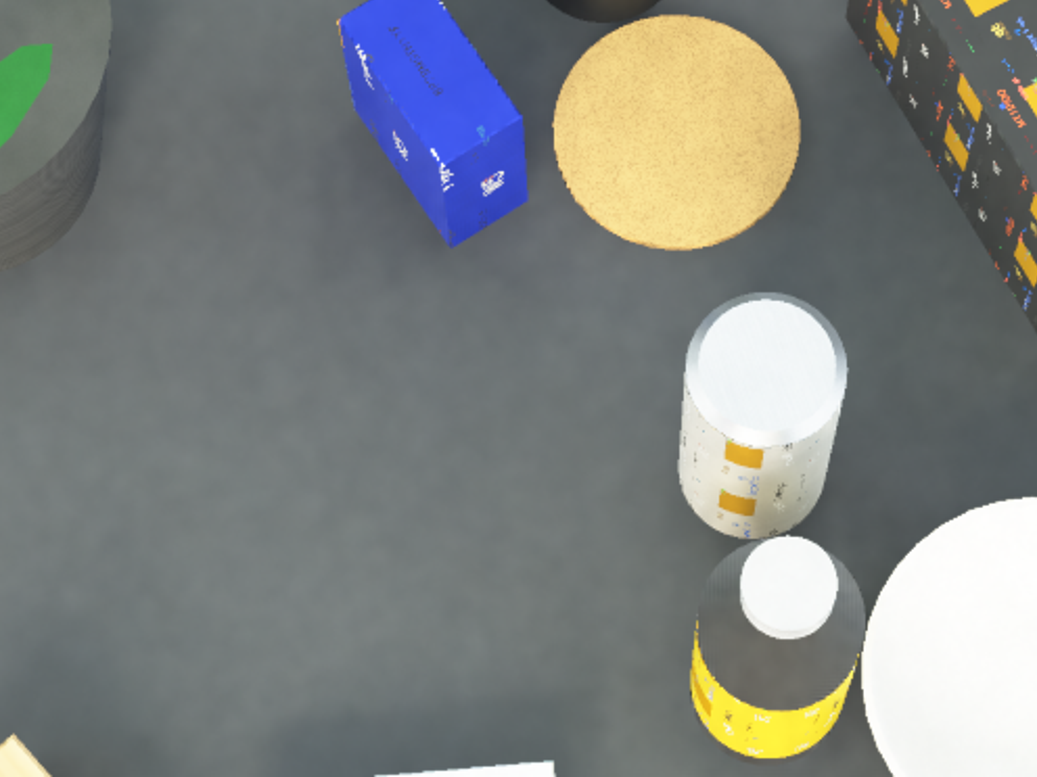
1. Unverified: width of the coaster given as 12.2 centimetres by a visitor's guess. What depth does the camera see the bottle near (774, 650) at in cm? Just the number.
112
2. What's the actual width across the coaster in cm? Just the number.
9.1
